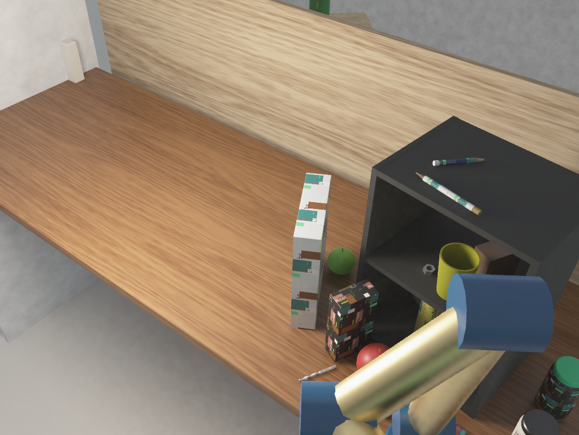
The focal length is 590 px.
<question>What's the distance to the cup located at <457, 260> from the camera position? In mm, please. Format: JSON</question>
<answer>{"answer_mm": 1056}</answer>
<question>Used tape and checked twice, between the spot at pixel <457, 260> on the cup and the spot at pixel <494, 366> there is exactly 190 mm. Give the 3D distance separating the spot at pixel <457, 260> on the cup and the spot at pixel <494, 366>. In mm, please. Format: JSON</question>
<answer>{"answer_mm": 190}</answer>
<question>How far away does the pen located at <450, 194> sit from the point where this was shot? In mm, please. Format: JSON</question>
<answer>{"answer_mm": 932}</answer>
